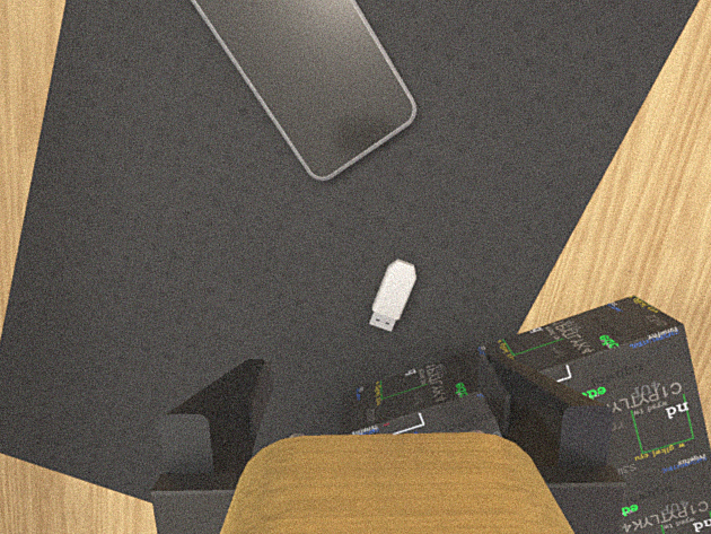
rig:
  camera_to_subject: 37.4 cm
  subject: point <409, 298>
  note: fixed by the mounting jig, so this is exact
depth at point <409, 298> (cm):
37.4
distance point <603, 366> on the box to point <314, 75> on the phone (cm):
28.9
